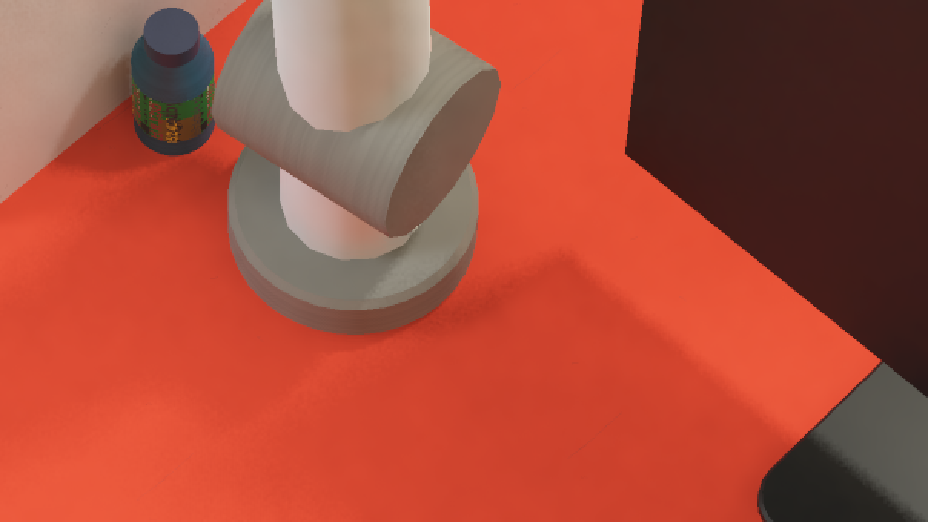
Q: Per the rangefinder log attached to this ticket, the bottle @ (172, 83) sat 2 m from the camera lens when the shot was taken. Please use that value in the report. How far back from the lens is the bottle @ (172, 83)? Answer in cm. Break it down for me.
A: Depth ~ 200.0 cm (given)
Answer: 200.0 cm
